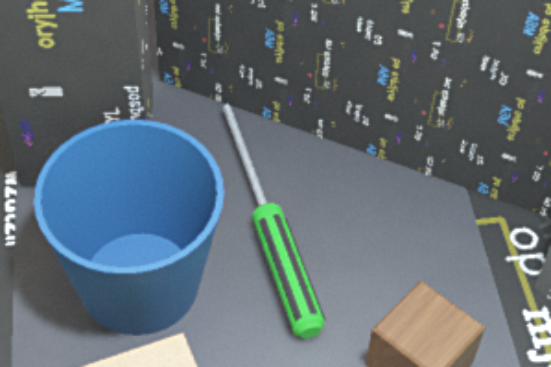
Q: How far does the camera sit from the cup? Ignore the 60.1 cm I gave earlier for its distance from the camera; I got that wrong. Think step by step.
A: Actual span ≈ 8.4 cm
Endpoints: (36, 198), (208, 247)
Apparent span = √((208 - 36)² + (247 - 198)²) = 179 px
Focal length ≈ 1120 px
Depth = focal length × actual span / apparent span = 1120 × 8.4 / 179 = 52.6 cm
